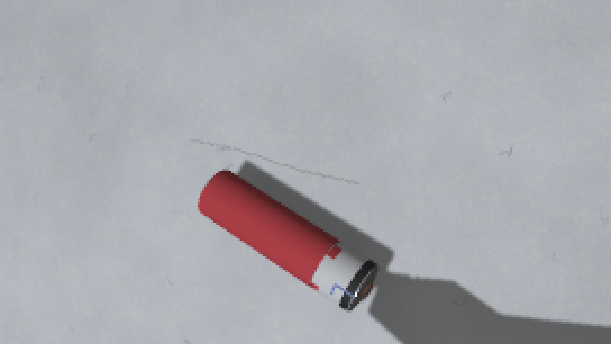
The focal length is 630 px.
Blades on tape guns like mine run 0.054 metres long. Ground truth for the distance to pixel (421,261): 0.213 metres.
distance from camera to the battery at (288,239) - 0.21 metres
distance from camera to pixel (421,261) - 0.213 metres
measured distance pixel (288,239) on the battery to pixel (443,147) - 0.062 metres
